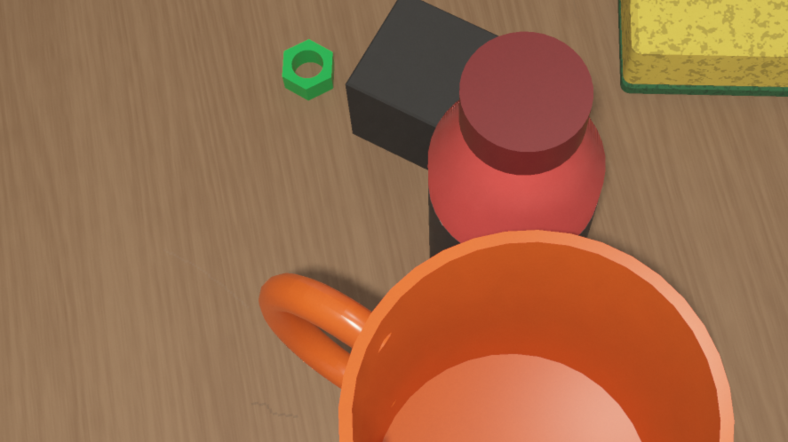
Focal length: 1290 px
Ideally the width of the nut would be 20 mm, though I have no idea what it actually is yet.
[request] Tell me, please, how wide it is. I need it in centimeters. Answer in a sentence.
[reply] Edge to edge, the nut spans 1.6 cm.
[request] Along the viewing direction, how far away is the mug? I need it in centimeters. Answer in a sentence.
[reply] The depth at the mug is 38.8 cm.
